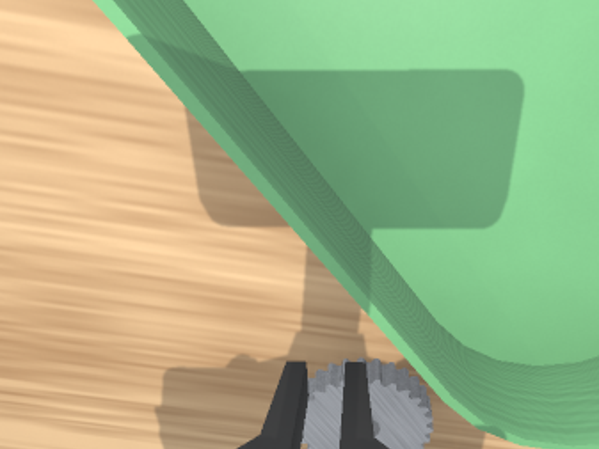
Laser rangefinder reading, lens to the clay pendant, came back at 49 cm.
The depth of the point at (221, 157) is 11.3 cm.
